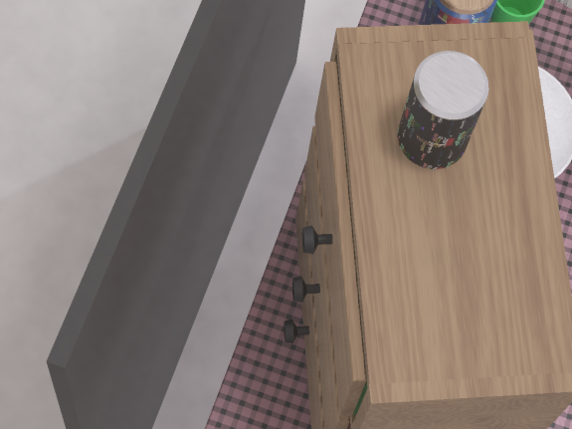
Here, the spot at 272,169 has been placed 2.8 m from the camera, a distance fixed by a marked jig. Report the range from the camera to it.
The answer is 2.8 m.
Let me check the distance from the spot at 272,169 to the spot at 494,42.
It comes to 1.29 m.
